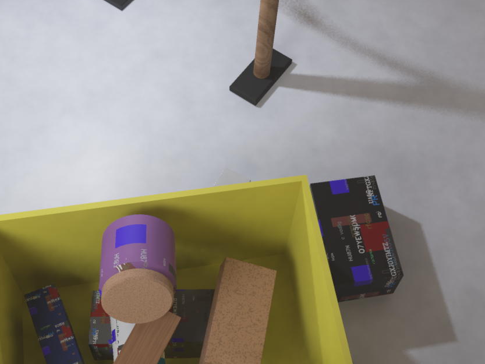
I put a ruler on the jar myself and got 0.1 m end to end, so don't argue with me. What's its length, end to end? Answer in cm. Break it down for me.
Physical span ≈ 10.0 cm (as stated)
There's nothing to calculate: the length is 10.0 cm.
